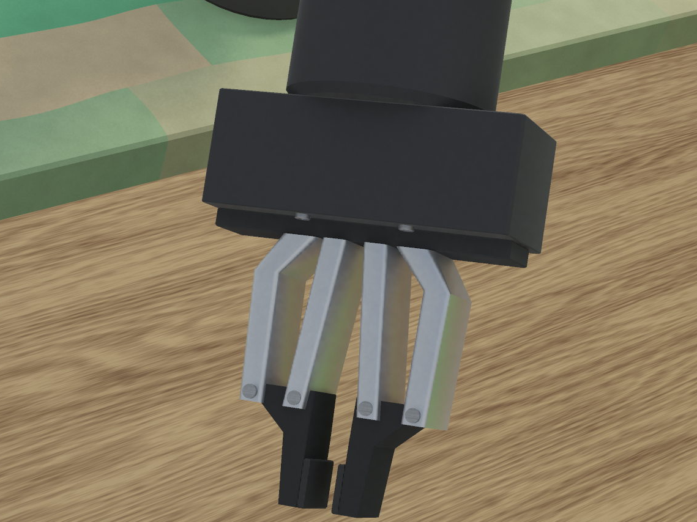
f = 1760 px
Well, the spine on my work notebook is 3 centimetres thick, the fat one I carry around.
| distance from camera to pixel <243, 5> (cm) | 96.6 |
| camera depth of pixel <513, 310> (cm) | 226 |
